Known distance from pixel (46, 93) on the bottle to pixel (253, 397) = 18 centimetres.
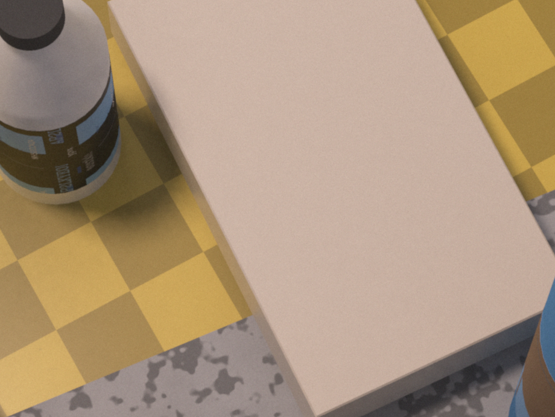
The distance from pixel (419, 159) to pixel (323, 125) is 5 centimetres.
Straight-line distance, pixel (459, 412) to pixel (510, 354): 4 centimetres.
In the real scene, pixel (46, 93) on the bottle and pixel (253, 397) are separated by 18 centimetres, point to point.
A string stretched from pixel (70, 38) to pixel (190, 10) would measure 12 centimetres.
